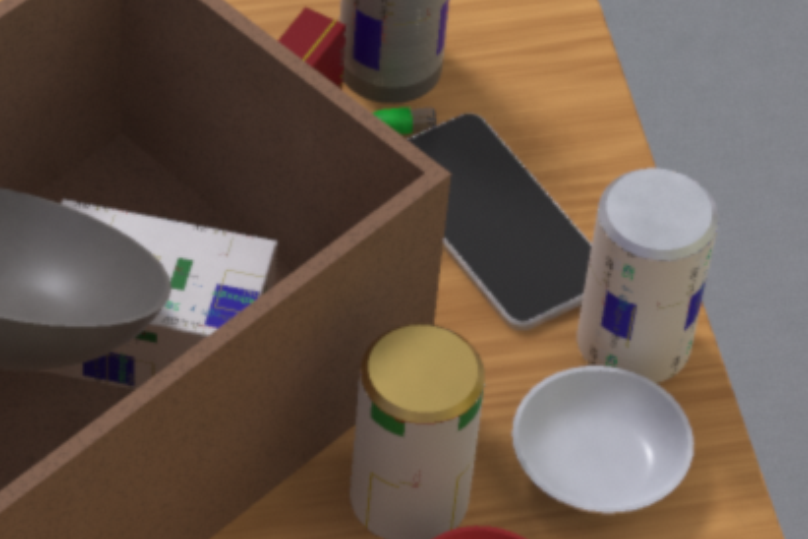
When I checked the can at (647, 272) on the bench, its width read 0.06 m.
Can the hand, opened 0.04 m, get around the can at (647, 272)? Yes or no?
no
